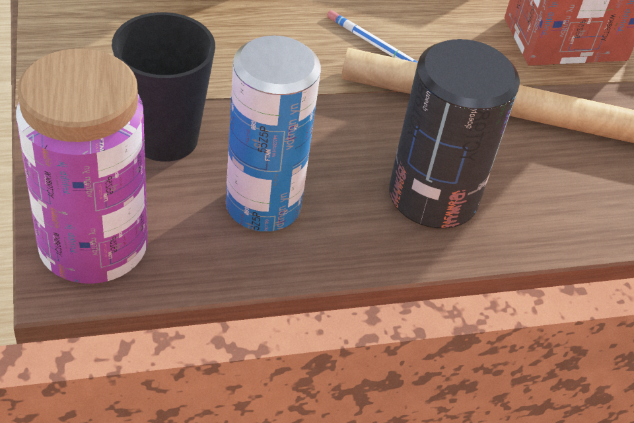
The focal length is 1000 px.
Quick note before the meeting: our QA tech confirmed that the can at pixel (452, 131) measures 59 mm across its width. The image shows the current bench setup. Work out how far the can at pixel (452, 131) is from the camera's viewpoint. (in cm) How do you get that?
True size = 5.9 cm (given)
Opposite edges: (404, 118), (498, 149)
Size in pixels = √((498 − 404)² + (149 − 118)²) = 99 px
Depth = focal length × true size / size in pixels = 1000 × 5.9 / 99 = 59.6 cm
